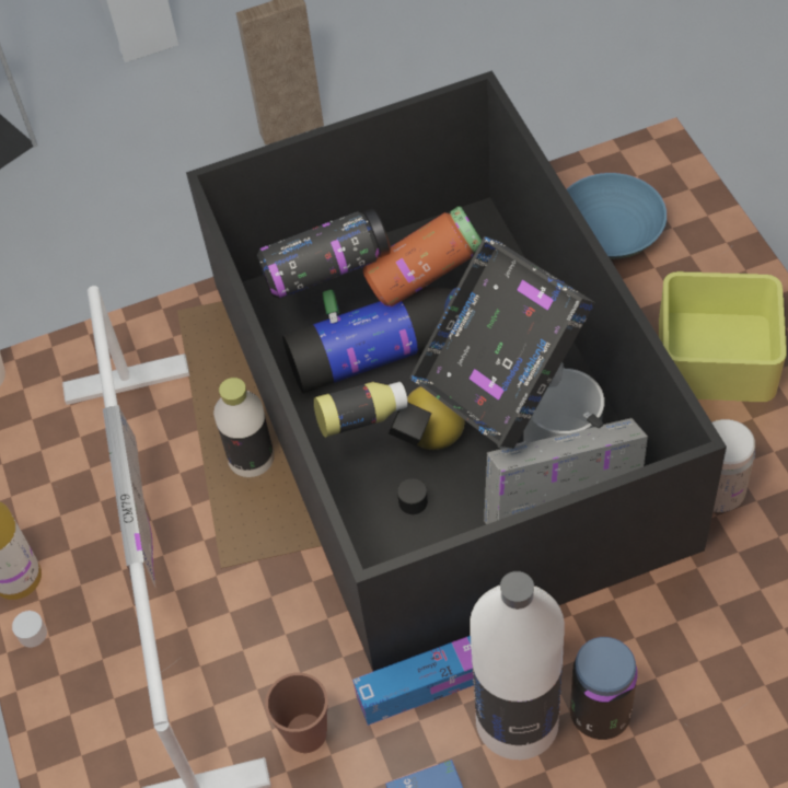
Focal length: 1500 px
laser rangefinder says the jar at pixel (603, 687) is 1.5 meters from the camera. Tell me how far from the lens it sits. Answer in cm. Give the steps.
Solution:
Depth = 150.0 cm (given)
No estimate is needed, so the answer is 150.0 cm.
